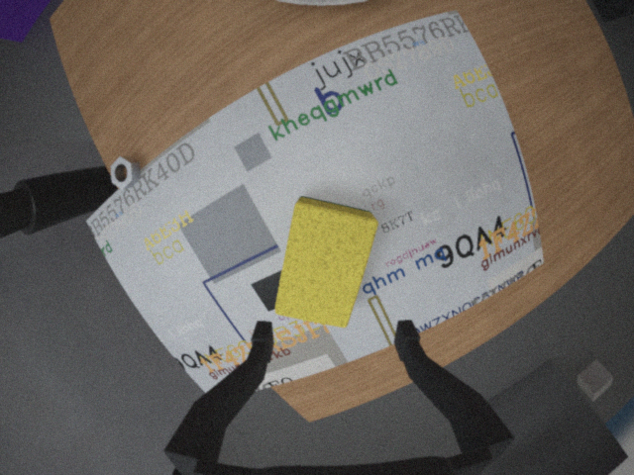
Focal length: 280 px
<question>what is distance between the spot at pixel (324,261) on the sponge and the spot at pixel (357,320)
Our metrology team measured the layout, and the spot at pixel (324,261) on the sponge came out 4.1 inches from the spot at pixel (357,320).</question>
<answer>4.1 inches</answer>
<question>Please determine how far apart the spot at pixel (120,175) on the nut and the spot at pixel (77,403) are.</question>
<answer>approx. 16.8 inches</answer>
